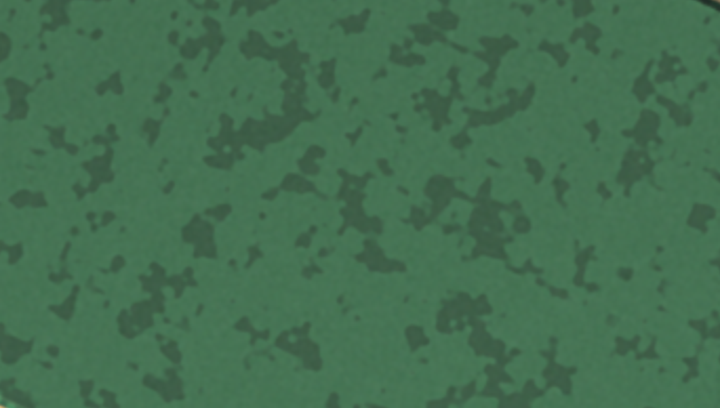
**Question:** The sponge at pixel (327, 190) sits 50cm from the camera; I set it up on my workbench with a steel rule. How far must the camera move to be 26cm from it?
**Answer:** 24cm

